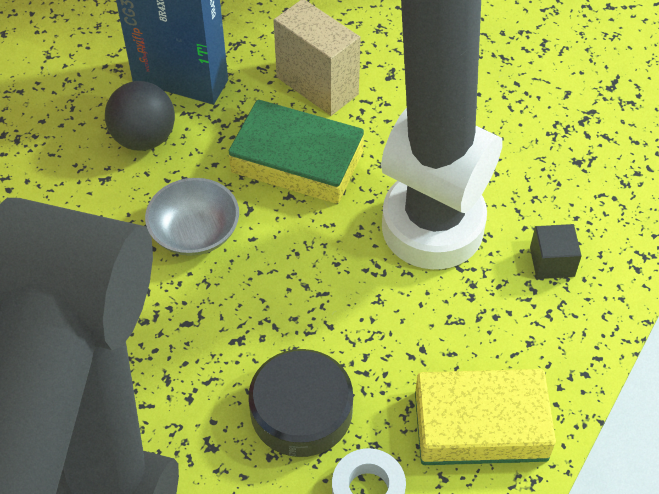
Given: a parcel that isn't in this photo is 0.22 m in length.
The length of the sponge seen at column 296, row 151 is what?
0.117 m

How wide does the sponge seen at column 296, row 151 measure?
0.078 m

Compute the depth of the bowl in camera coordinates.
1.051 m

